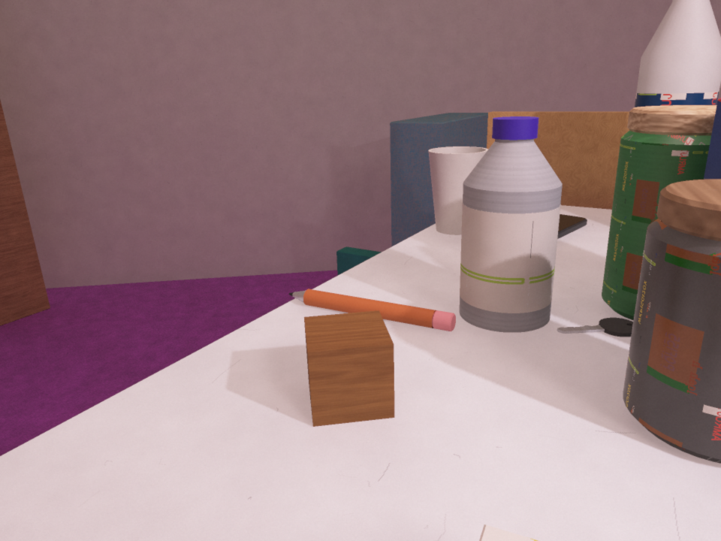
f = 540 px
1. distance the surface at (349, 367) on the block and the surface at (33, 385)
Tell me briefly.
Approximately 216.2 cm.
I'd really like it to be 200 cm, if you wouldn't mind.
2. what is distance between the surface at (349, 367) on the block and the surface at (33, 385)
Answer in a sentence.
They're about 216.2 cm apart.
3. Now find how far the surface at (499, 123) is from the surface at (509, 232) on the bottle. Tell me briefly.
Around 7.3 cm, point to point.
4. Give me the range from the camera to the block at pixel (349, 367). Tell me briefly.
27.7 cm.
